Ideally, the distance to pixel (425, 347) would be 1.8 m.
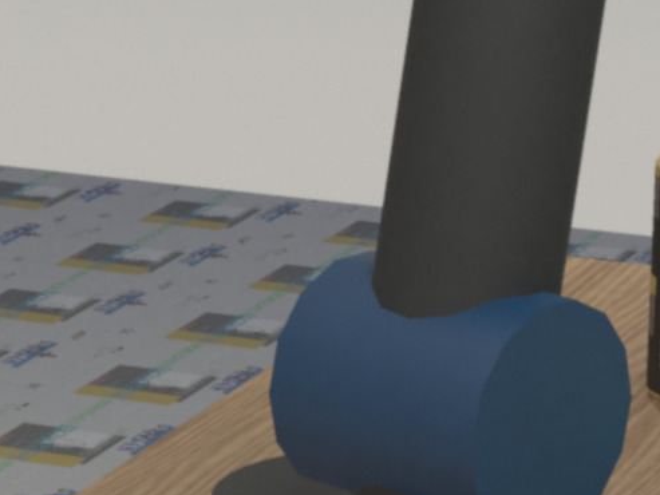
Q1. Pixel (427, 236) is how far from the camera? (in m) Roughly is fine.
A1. Depth: 1.5 m.

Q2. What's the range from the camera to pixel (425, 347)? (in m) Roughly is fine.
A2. Depth: 1.5 m.

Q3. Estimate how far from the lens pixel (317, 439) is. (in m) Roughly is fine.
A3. Somewhere near 1.5 m.

